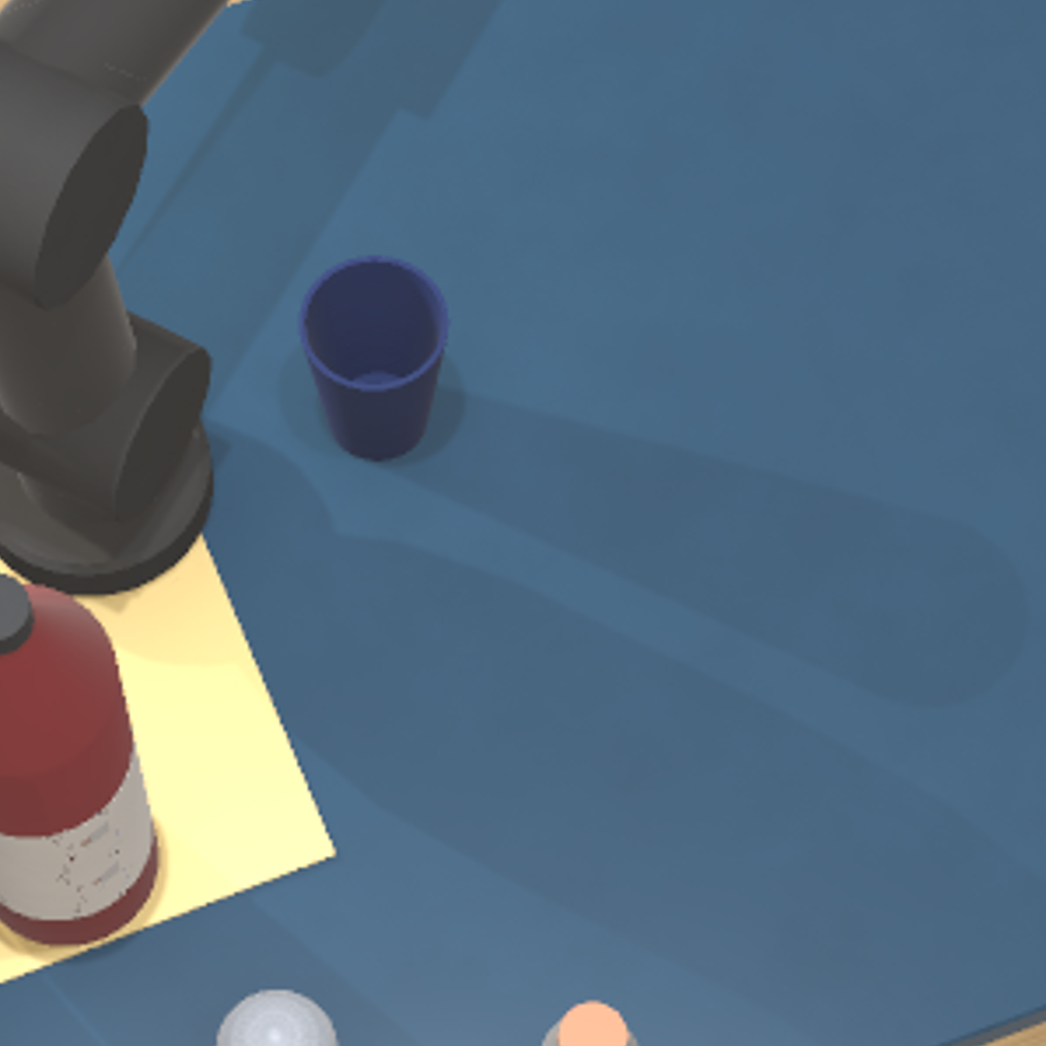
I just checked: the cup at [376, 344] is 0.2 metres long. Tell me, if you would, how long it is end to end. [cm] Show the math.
True size = 20.0 cm (given)
No estimate is needed, so the answer is 20.0 cm.
